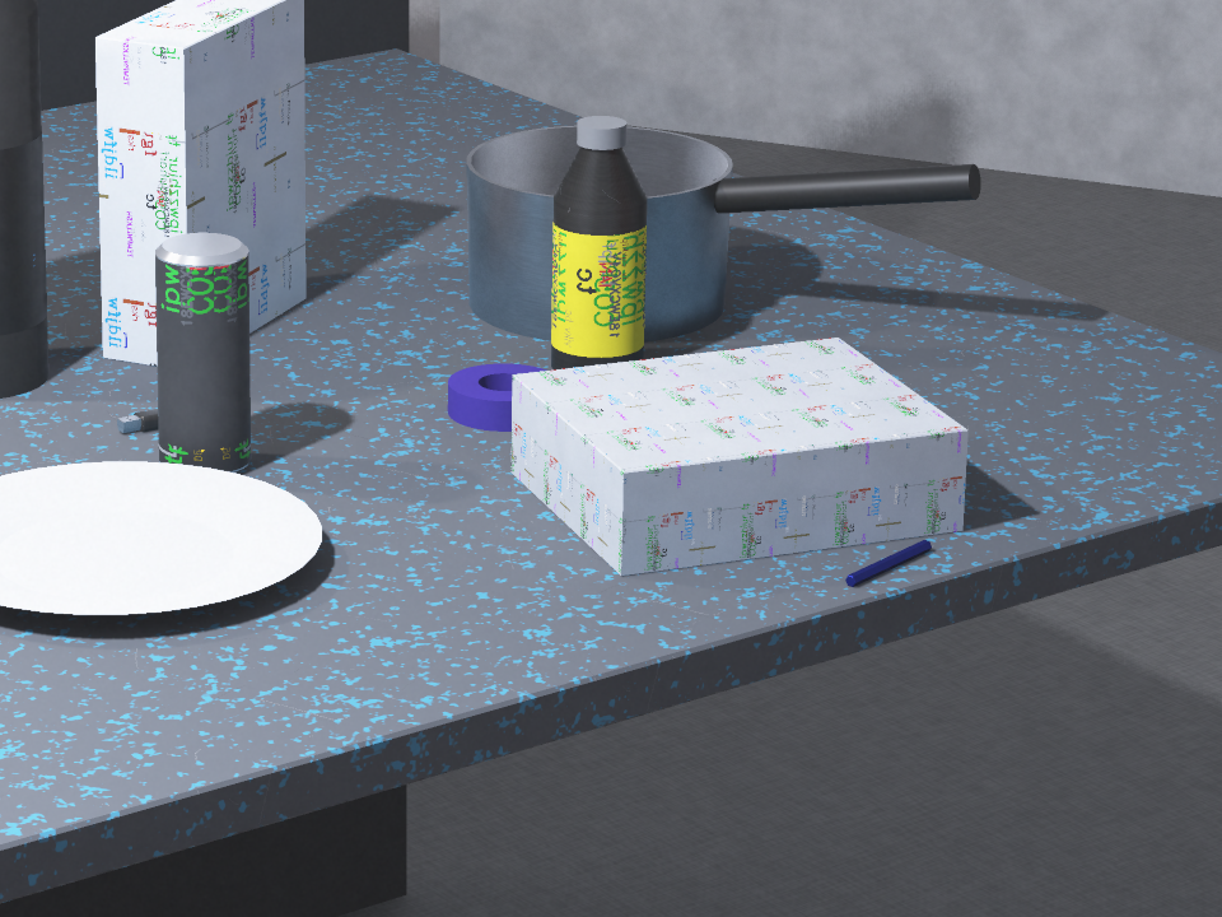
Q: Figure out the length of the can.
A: roughly 13 centimeters
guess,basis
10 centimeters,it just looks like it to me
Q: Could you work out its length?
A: roughly 13 centimeters
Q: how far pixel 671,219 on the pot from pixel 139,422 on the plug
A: roughly 37 centimeters
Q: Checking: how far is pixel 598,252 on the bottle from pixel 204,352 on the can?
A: roughly 29 centimeters
